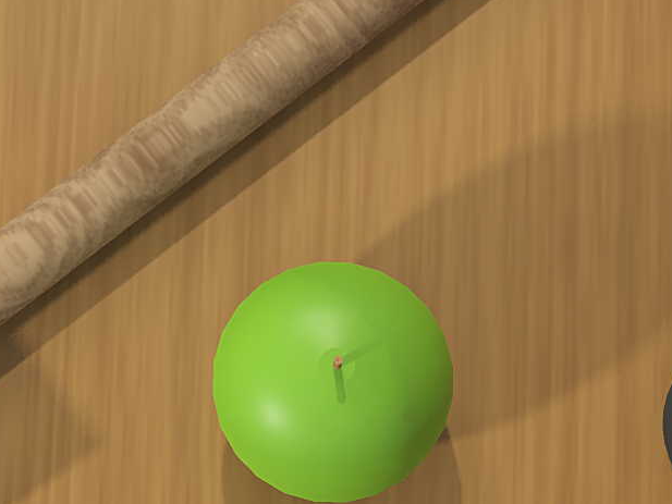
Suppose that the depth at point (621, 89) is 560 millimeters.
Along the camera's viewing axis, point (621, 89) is 560 millimeters out.
